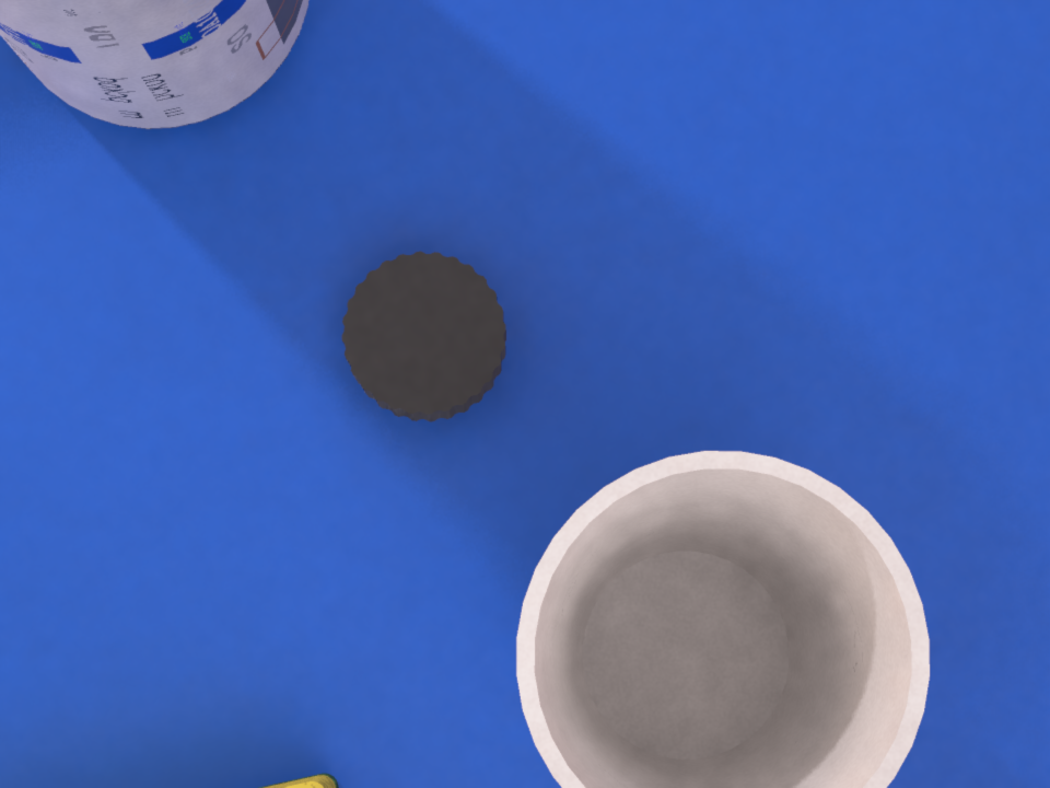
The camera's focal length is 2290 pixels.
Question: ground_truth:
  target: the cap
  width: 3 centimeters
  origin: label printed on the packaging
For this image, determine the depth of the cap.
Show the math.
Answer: Actual size ≈ 3.0 cm (as stated)
Endpoints: (341, 336), (505, 336)
Size in pixels = 505 - 341 = 164 px
Depth = focal length * actual size / size in pixels = 2290 * 3.0 / 164 = 41.9 cm
